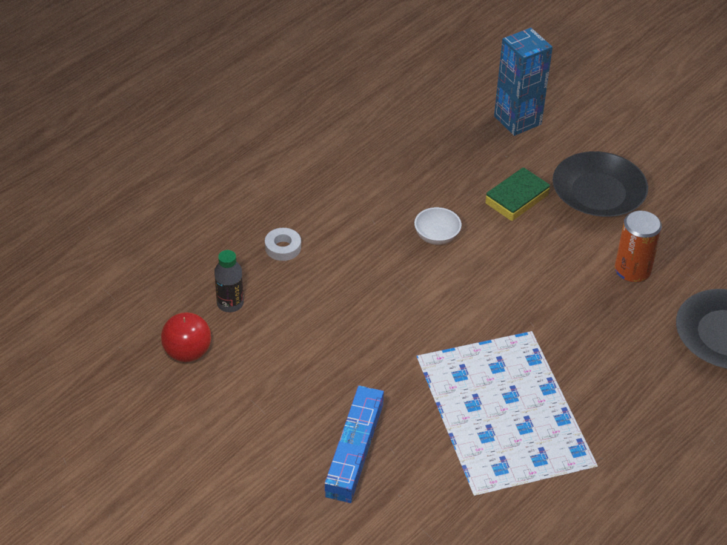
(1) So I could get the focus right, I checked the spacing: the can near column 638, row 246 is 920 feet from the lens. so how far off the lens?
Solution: Roughly 8 feet. The 920 feet figure must have the wrong number or unit.
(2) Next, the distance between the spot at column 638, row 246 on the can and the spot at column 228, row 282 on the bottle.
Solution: roughly 2 feet
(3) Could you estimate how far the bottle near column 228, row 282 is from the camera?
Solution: roughly 8 feet
